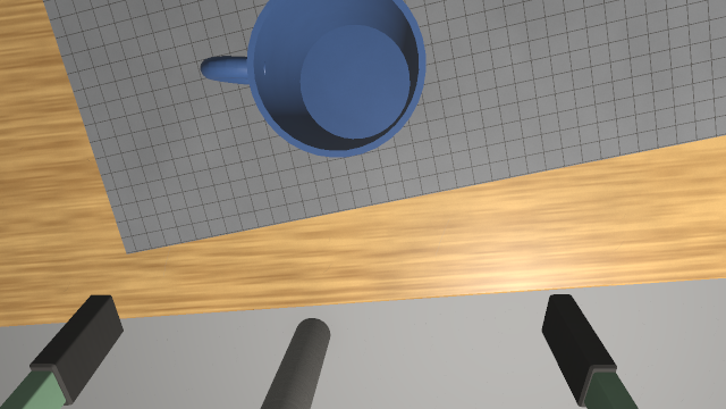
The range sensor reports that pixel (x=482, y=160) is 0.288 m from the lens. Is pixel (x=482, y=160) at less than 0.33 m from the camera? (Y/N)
Y

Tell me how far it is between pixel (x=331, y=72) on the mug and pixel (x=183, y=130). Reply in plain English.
I get 0.11 m.

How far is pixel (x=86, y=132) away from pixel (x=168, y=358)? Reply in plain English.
1.02 m

